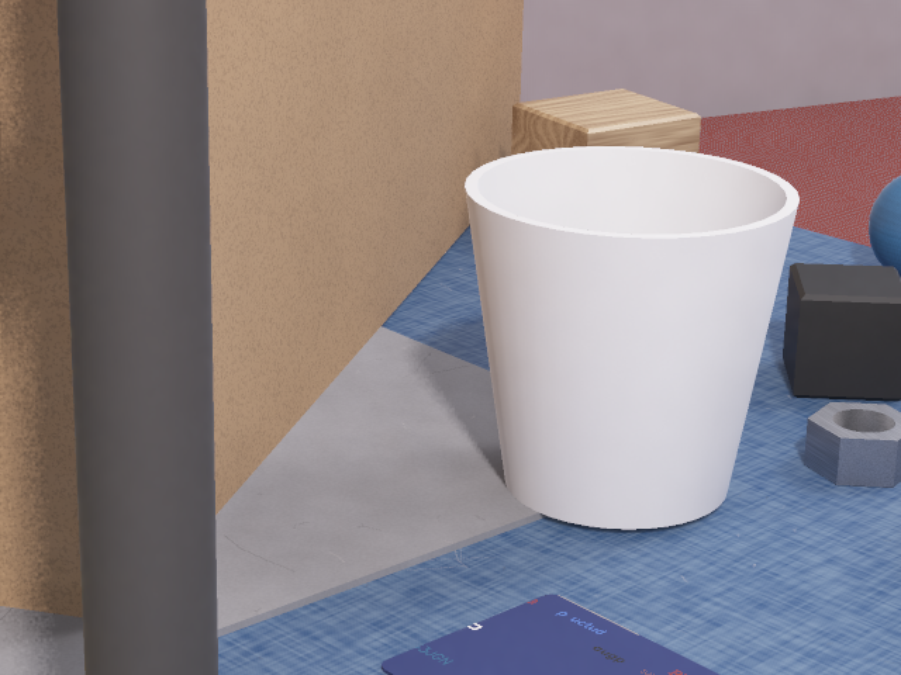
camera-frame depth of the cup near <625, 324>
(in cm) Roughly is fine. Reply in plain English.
The depth at the cup near <625, 324> is 50 cm.
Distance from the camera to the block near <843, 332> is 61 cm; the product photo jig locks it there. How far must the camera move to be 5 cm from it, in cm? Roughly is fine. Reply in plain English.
That would be 56 cm.
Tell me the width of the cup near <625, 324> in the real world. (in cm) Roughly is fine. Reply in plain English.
The cup near <625, 324> has a width of 7 cm.
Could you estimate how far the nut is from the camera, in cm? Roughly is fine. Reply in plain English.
The distance between the lens and the nut is 56 cm.
